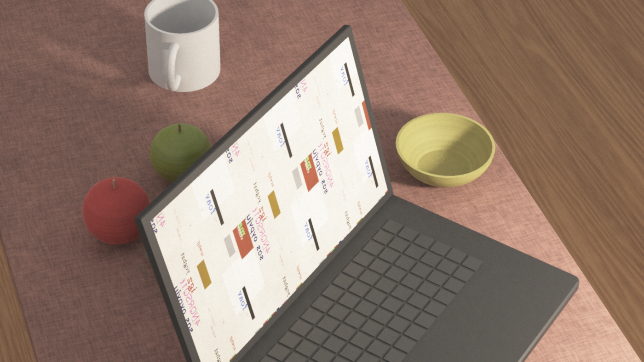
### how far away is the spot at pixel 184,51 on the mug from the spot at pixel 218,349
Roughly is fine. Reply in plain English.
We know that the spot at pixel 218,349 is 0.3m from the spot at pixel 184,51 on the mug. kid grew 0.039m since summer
The direct distance between the spot at pixel 184,51 on the mug and the spot at pixel 218,349 works out to 0.3m.

